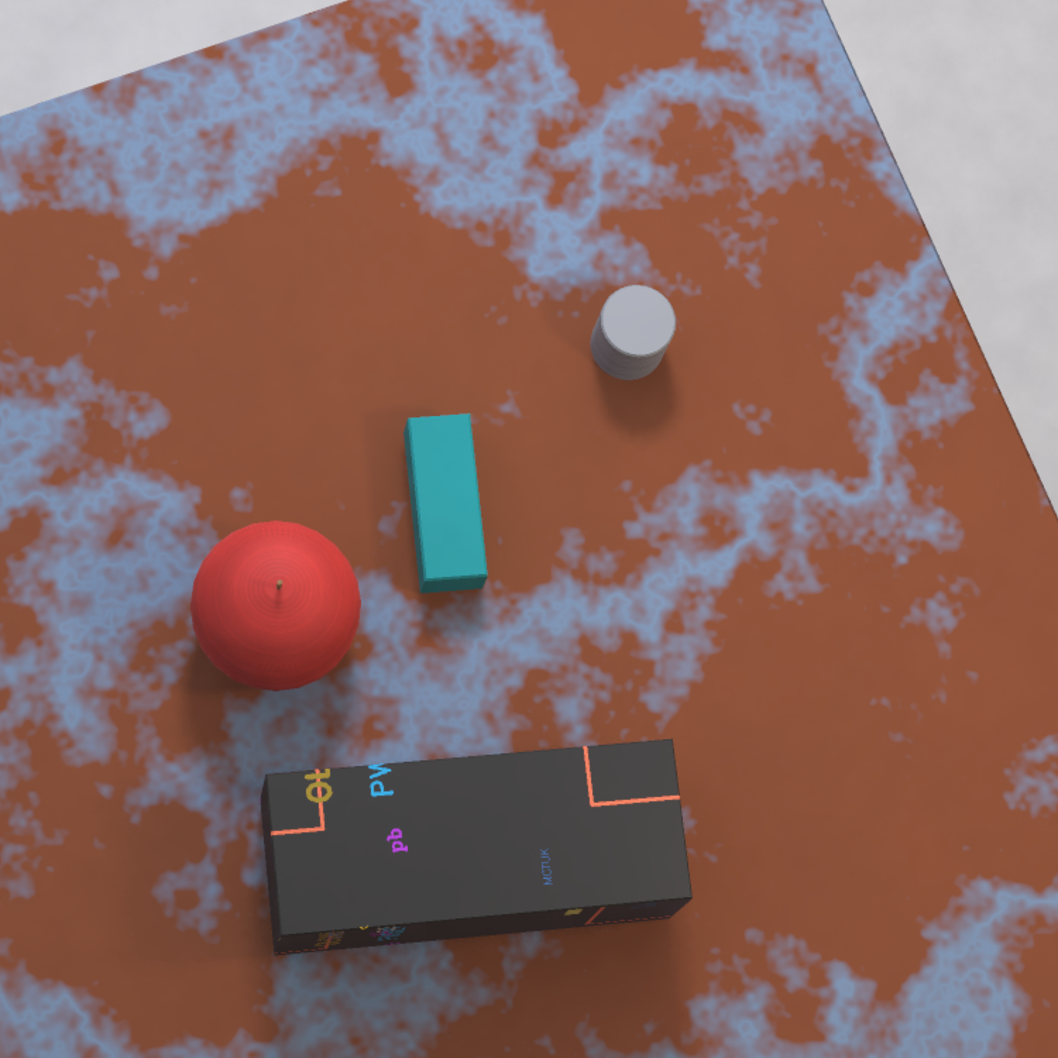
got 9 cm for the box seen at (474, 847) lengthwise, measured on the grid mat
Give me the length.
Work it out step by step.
Actual size = 9.0 cm (as stated)
Answer: 9.0 cm
